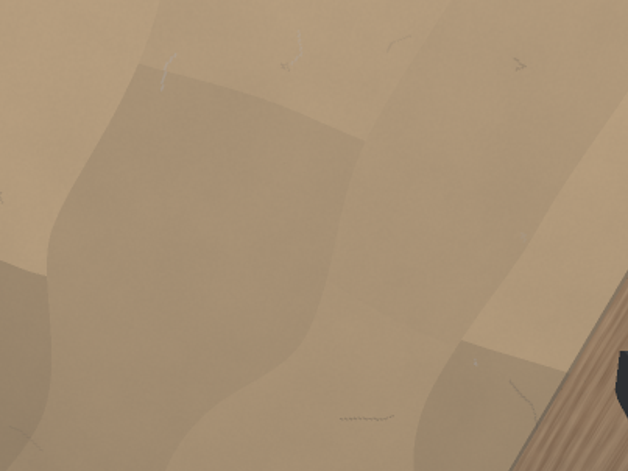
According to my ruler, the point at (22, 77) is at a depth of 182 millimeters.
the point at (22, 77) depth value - 182 millimeters
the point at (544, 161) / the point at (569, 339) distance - 44 millimeters
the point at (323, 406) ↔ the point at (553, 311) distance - 60 millimeters
